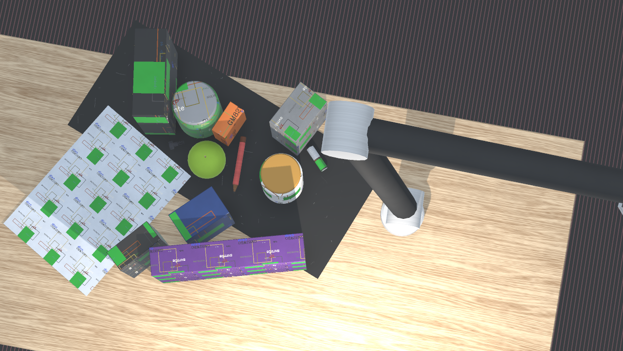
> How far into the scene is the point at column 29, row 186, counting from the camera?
around 2.74 m
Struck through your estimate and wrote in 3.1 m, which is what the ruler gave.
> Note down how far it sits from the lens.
3.1 m
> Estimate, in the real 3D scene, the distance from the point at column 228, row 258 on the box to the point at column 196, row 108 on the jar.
around 0.33 m
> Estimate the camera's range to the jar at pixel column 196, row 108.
around 2.96 m
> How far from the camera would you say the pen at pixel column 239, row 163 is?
around 3.09 m
